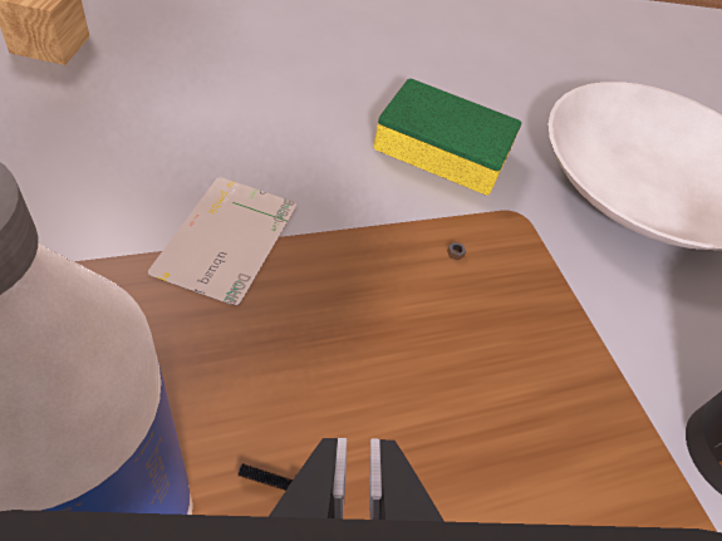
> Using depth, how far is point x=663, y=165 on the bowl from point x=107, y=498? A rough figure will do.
44 cm
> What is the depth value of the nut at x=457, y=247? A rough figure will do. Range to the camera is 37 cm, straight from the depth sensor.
37 cm
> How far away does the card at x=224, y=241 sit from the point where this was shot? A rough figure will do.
35 cm
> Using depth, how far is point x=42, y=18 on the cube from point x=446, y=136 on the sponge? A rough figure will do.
28 cm
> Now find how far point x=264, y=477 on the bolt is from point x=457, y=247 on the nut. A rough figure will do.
18 cm
